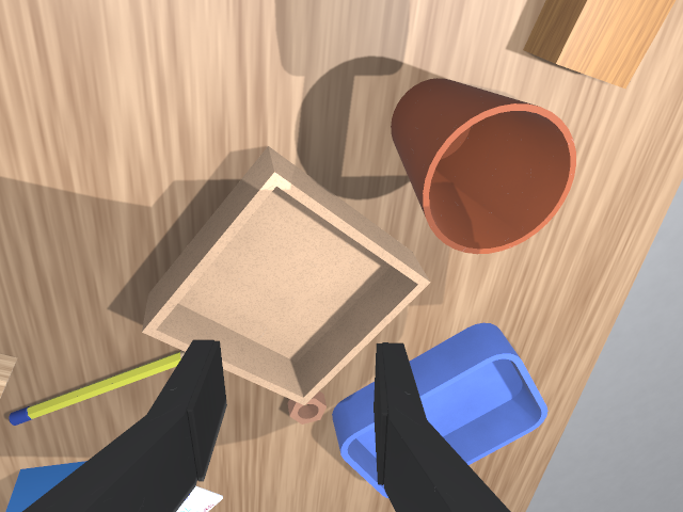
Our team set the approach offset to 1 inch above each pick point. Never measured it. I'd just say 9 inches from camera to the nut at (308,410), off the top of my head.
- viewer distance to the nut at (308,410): 17 inches
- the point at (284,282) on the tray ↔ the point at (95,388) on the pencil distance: 6 inches
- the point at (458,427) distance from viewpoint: 19 inches
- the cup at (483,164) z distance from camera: 12 inches
